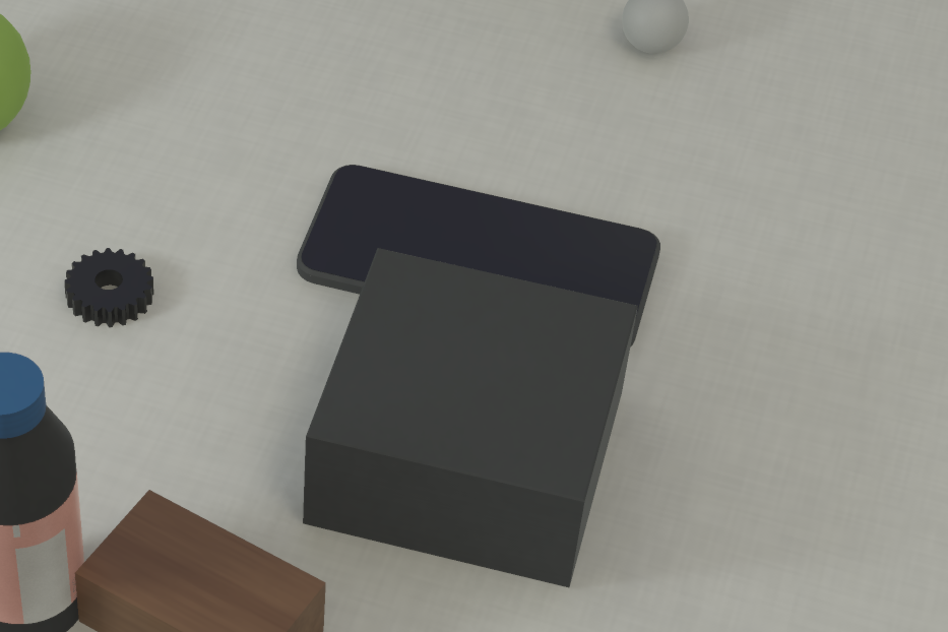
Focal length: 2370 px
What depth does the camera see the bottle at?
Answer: 86.3 centimeters
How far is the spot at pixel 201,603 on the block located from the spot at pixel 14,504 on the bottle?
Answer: 8.8 centimeters
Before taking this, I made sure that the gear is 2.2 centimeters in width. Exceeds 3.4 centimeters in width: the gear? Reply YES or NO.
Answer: NO
